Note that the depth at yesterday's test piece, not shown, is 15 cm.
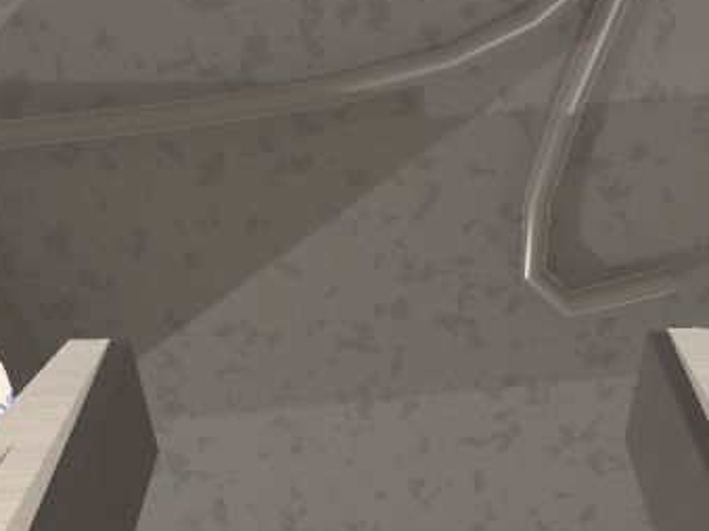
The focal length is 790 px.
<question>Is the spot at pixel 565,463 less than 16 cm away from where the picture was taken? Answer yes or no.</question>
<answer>no</answer>
